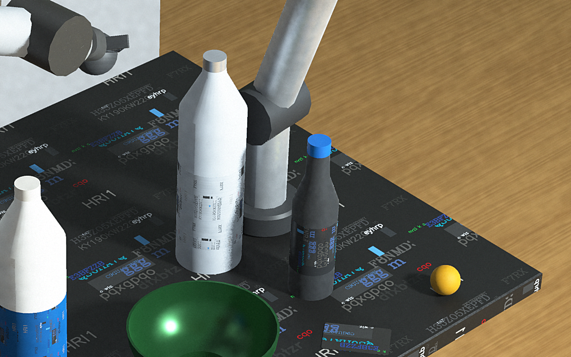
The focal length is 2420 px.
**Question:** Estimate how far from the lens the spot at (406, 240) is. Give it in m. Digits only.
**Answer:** 3.27

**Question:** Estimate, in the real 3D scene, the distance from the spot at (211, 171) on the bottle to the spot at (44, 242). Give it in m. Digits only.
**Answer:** 0.35

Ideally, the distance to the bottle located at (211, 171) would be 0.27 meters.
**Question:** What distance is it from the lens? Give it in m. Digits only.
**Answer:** 3.1

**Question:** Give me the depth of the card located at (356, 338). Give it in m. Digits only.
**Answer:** 3.09

